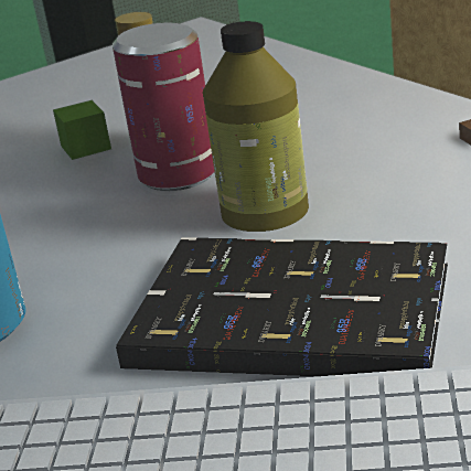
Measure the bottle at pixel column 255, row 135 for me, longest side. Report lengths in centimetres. I'd say 15 cm.
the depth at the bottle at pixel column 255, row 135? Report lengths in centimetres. About 71 cm.
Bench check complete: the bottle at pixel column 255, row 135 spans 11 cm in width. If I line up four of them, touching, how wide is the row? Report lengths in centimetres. That would be 44 cm.
